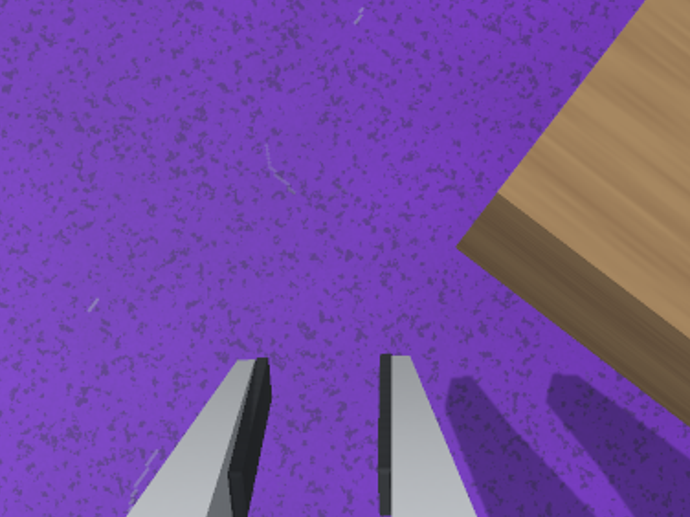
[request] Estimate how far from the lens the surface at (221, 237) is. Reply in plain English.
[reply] It's about 7.3 in away.
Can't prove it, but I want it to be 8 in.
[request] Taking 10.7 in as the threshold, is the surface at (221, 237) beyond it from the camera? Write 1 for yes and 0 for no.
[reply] 0
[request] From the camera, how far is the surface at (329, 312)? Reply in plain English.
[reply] The camera is 7.2 in from the surface at (329, 312).
